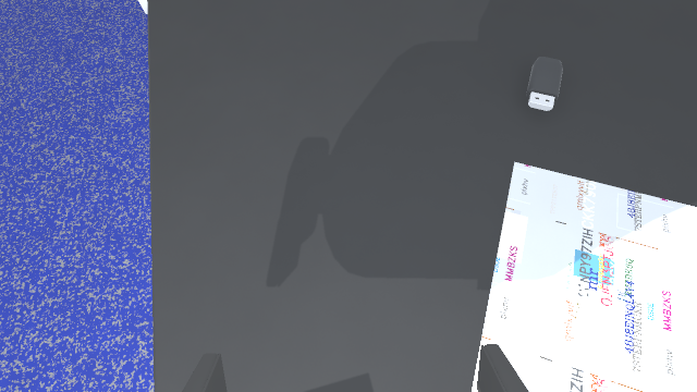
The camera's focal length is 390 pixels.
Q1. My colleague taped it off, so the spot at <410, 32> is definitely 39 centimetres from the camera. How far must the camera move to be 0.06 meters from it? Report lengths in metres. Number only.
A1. 0.33

